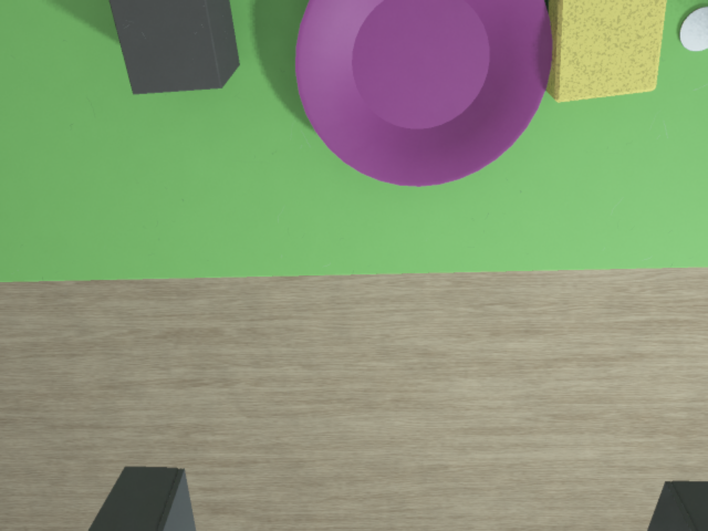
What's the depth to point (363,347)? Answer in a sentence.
It's roughly 1.311 m from the lens.

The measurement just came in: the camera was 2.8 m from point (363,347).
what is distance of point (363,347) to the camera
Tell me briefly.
Using the given value, 2.8 m.

